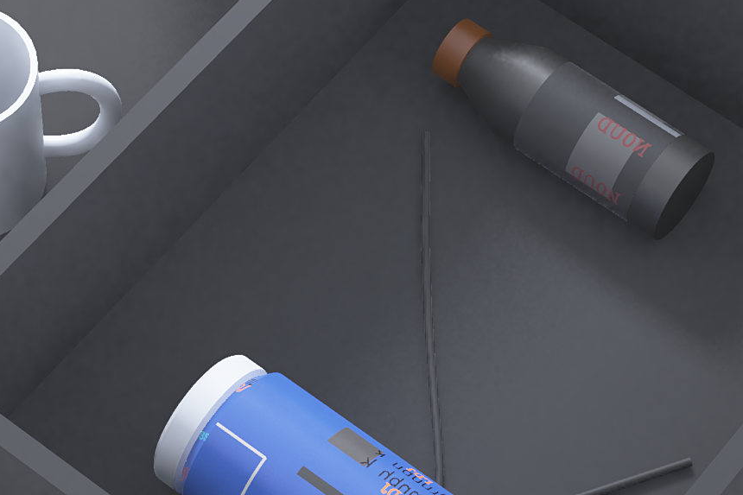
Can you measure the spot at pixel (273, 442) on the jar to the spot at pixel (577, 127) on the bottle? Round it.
0.2 m
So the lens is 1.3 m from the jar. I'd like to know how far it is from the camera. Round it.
1.3 m
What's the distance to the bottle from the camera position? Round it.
1.4 m
